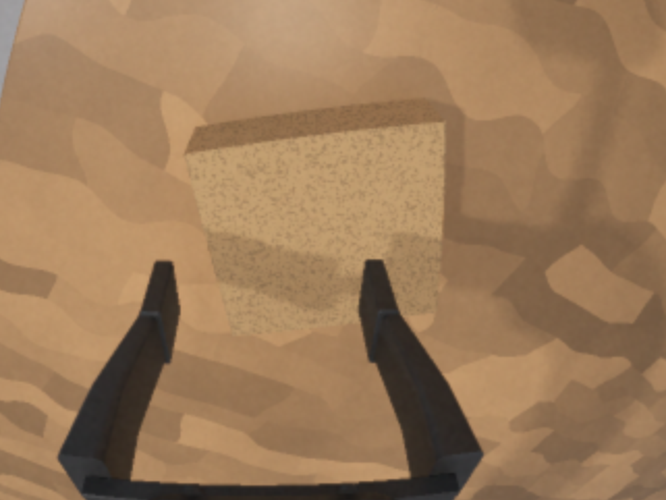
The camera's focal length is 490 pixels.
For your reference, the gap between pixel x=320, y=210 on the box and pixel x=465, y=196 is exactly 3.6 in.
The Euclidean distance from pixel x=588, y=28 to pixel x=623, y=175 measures 3.8 in.
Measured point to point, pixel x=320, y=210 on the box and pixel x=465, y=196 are 3.6 in apart.
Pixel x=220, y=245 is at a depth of 8.7 in.
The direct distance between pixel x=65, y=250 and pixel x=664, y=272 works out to 16.4 in.
